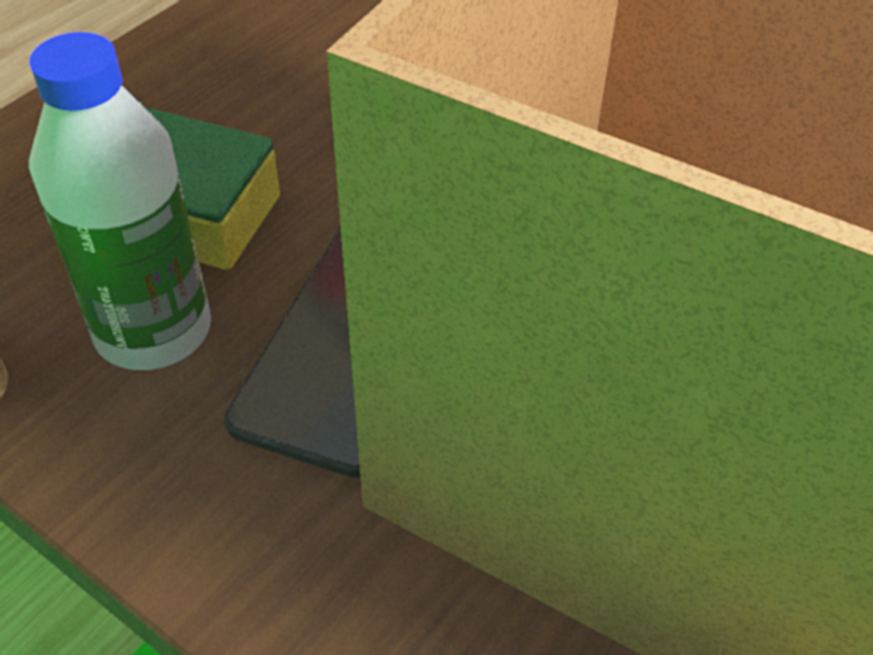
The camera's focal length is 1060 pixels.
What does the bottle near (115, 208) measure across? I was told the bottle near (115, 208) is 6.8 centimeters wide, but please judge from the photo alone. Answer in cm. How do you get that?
Distance from the camera ≈ 42.1 cm
Edges: (50, 221), (179, 178)
Size in the image = √((179 − 50)² + (221 − 178)²) = 136 px
Physical size = distance from the camera × size in the image / focal length = 42.1 × 136 / 1060 = 5.4 cm
